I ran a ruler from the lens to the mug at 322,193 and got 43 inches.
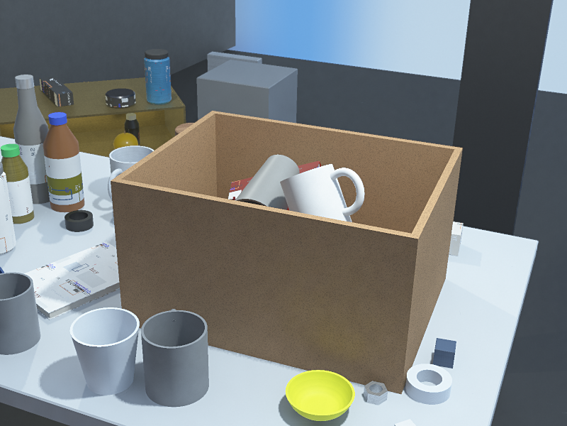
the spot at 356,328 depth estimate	42.8 inches
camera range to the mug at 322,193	43 inches
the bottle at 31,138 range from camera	61.8 inches
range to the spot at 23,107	61.2 inches
